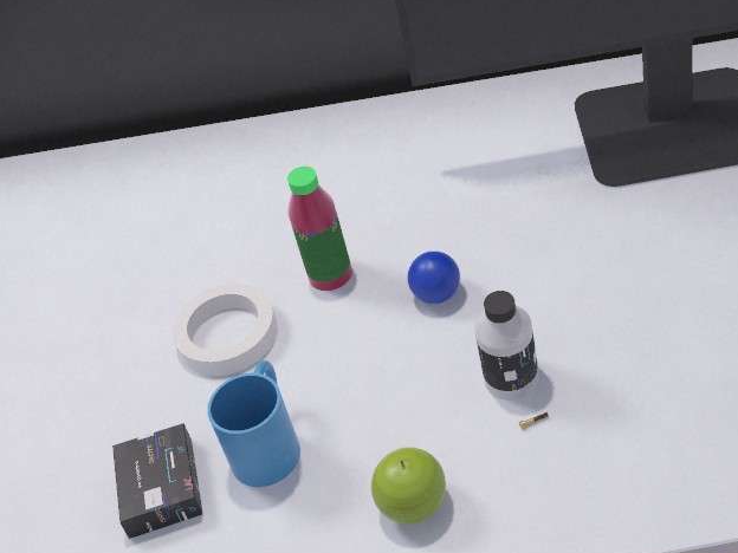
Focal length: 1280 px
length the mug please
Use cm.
Estimated 10.9 centimetres.

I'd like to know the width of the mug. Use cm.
I'd say 6.5 centimetres.

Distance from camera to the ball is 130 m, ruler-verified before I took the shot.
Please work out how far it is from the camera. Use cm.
It looks closer to 134.9 centimetres, so I'd double-check that 130 m.

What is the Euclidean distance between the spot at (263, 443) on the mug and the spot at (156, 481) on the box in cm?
About 11.4 centimetres apart.

